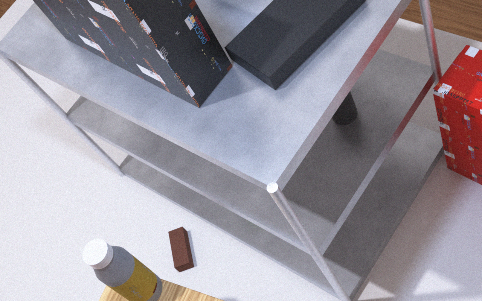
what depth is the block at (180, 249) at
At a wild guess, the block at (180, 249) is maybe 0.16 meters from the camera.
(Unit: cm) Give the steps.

Physical span ≈ 2.6 cm
Endpoints: (172, 251), (190, 247)
Span in pixels = √((190 - 172)² + (251 - 247)²) = 18 px
Focal length ≈ 690 px
Distance from the camera = focal length × physical span / span in pixels = 690 × 2.6 / 18 = 99.7 cm
